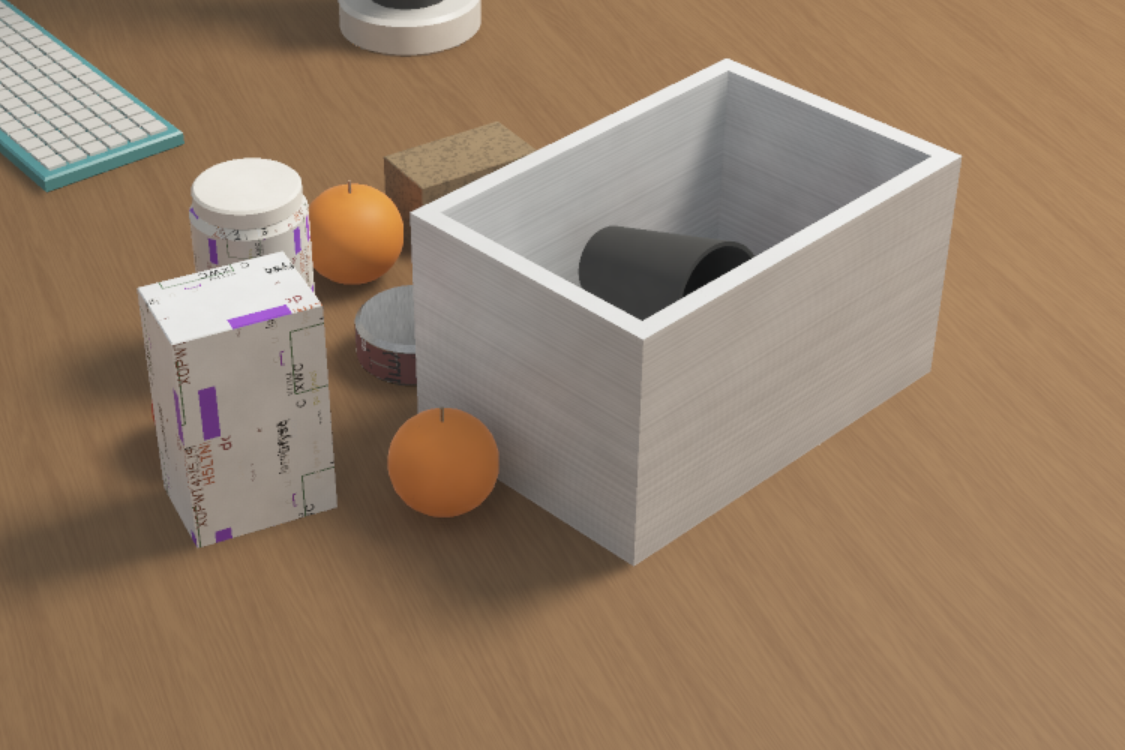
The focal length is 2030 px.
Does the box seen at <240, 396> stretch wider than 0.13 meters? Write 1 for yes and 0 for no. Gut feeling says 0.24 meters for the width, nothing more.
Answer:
0
